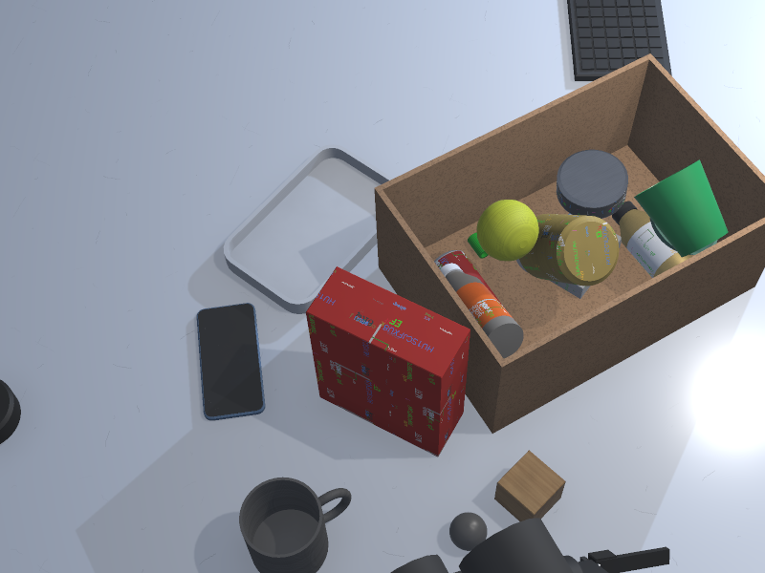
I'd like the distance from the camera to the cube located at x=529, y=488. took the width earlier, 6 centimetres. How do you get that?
Physical size = 6.0 cm (as stated)
Edge pixels: (508, 471), (550, 508)
Size in pixels = √((550 − 508)² + (508 − 471)²) = 56 px
Focal length ≈ 1170 px
Depth = focal length × physical size / size in pixels = 1170 × 6.0 / 56 = 125.4 cm
